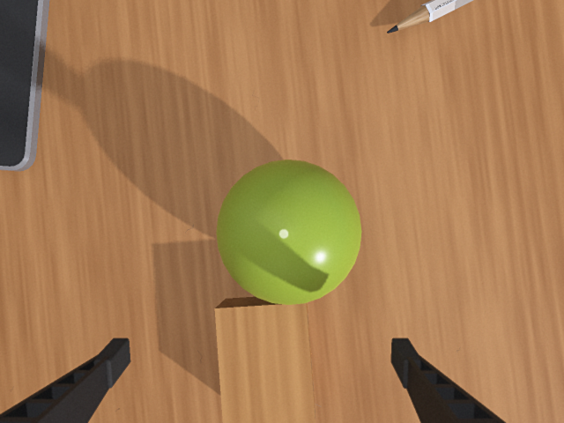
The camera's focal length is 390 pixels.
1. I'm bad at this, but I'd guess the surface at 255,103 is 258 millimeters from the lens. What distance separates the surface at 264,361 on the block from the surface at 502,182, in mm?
155 millimeters
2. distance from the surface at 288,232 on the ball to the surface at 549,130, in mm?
160 millimeters
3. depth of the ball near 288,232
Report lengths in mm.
151 millimeters
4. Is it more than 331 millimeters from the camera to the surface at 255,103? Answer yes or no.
no
